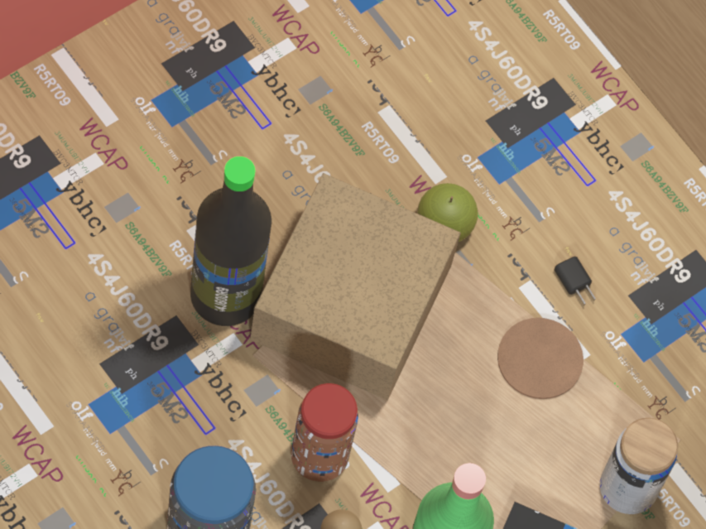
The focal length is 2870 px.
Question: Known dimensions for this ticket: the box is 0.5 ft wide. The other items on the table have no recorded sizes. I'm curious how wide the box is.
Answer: 0.5 ft

